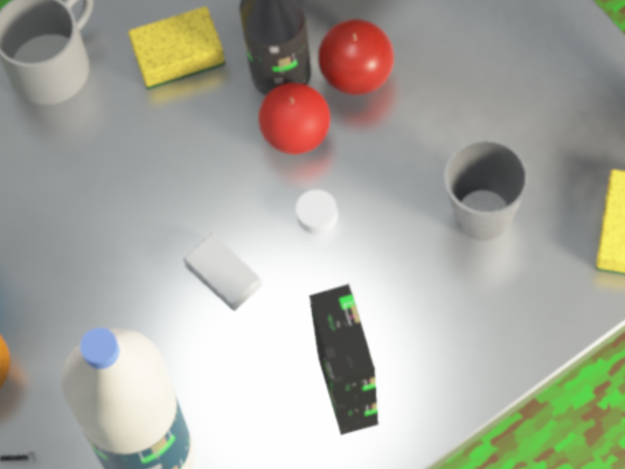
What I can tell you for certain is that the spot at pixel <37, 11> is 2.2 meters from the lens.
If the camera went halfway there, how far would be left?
1.1 meters
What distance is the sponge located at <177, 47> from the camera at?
2.19 meters
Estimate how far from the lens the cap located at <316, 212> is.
2.12 meters
